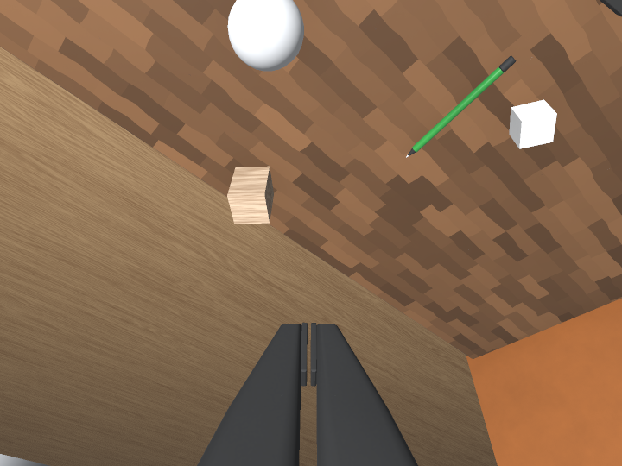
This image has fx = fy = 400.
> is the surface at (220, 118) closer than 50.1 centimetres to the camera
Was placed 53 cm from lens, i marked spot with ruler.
No
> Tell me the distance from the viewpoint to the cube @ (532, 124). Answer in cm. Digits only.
48.3
